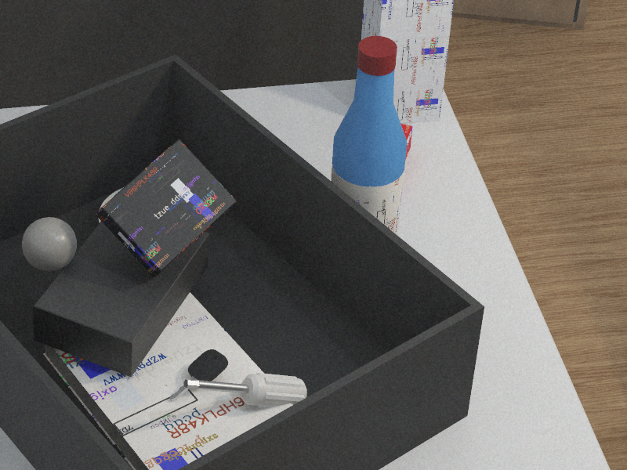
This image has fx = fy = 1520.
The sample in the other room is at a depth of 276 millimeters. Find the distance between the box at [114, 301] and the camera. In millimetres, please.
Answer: 1186 millimeters
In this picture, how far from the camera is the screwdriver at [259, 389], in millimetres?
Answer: 1149 millimeters
